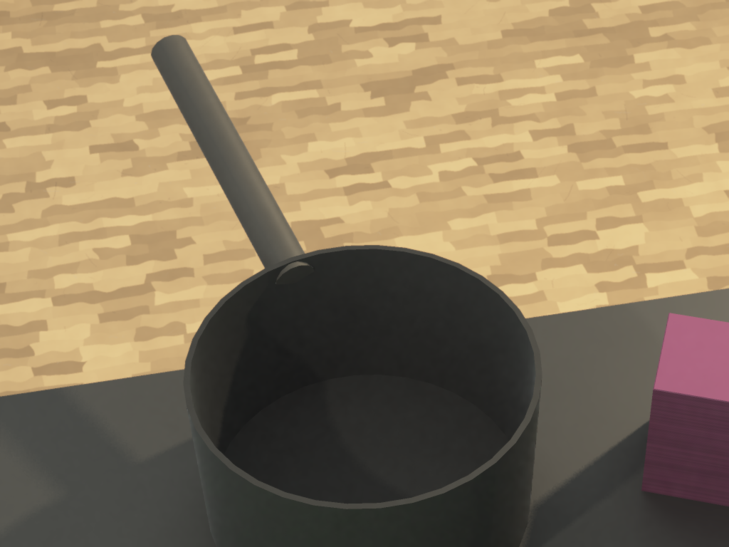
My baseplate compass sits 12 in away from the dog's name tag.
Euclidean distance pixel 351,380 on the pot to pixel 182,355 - 45.8 in
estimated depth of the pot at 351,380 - 38.8 in
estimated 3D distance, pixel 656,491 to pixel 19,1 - 75 in
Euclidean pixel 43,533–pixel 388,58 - 65.6 in
